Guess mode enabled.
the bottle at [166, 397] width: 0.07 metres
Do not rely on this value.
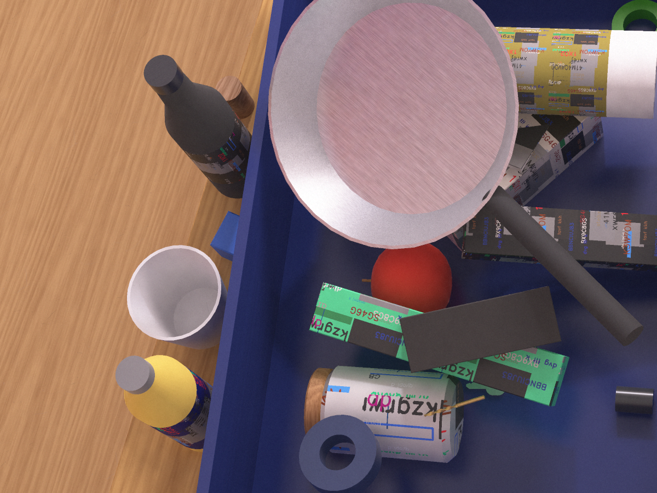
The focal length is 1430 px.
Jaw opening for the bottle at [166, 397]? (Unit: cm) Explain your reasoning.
Distance ≈ 122.9 cm
Edges: (150, 426), (184, 366)
Apparent size = √((184 − 150)² + (426 − 366)²) = 69 px
Actual size = distance × apparent size / focal length = 122.9 × 69 / 1430 = 5.9 cm
